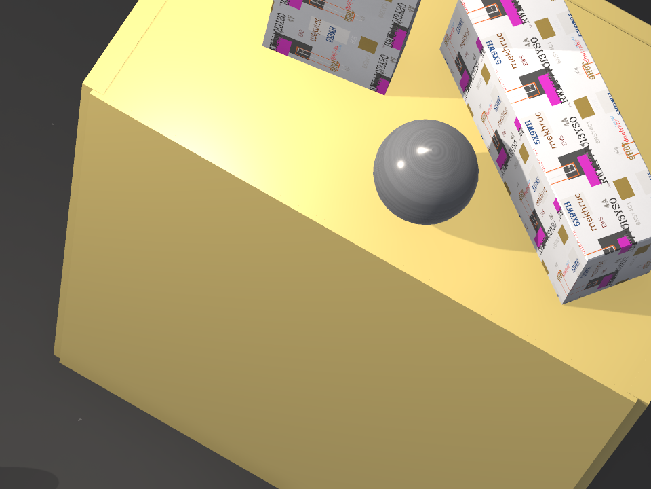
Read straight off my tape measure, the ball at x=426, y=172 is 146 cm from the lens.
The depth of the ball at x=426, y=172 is 146 cm.
